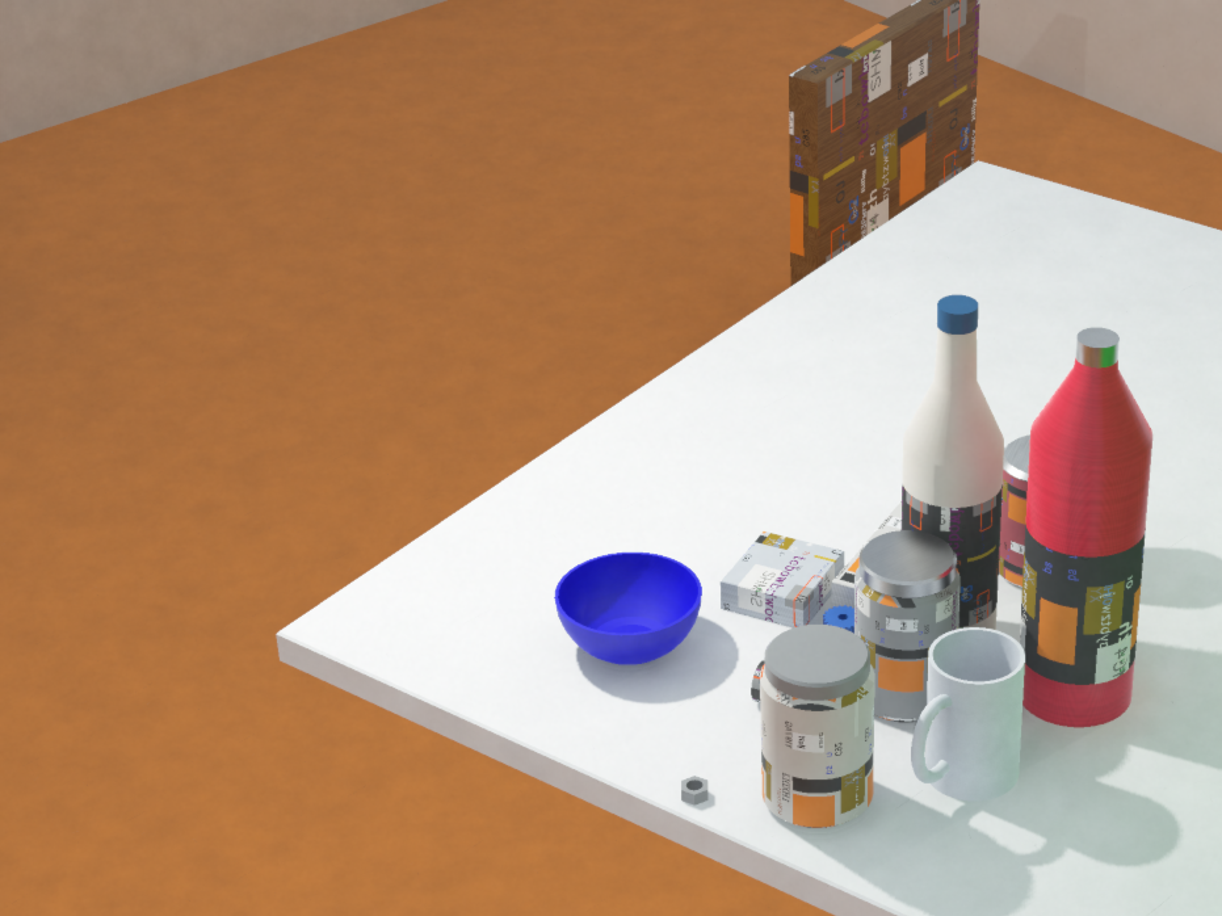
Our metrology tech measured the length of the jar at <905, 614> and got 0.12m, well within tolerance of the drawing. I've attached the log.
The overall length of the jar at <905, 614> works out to 0.12m.
